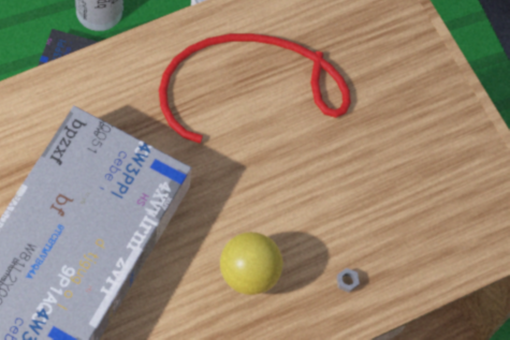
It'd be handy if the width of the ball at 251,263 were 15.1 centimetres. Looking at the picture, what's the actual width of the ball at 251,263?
3.8 centimetres

